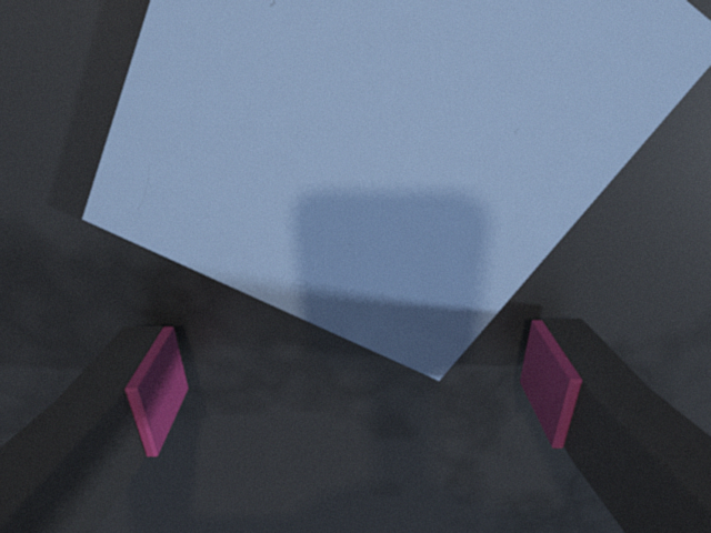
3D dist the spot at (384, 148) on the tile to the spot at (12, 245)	0.076 metres
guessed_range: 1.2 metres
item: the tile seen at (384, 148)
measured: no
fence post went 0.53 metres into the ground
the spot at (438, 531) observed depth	0.135 metres
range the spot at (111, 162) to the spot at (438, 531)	0.131 metres
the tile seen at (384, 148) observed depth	0.076 metres
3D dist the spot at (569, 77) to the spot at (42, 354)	0.12 metres
